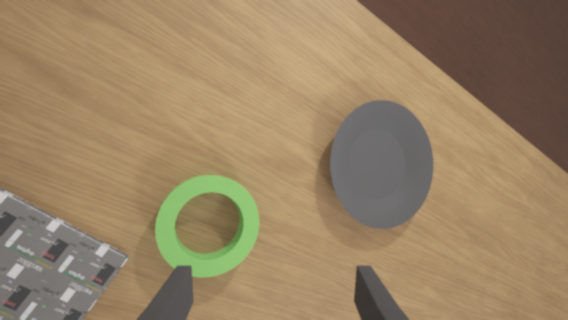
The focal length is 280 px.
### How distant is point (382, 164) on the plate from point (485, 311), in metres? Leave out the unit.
0.357

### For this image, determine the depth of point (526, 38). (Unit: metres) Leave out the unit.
1.672

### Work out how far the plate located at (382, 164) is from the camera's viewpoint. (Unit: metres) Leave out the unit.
0.429

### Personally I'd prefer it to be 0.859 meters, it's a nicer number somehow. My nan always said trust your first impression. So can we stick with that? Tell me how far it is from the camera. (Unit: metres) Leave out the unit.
0.429

